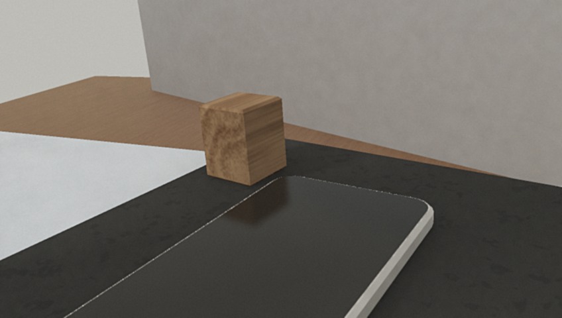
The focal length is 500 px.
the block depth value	239mm
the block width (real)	41mm
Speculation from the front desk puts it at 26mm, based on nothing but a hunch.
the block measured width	41mm
